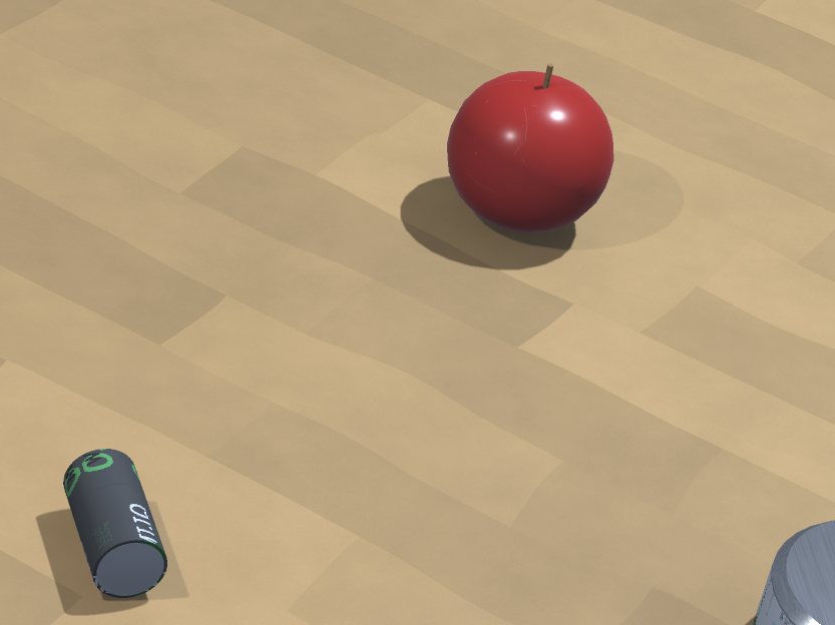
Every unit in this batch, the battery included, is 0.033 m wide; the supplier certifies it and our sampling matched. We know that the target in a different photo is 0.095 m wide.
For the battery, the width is 0.033 m.
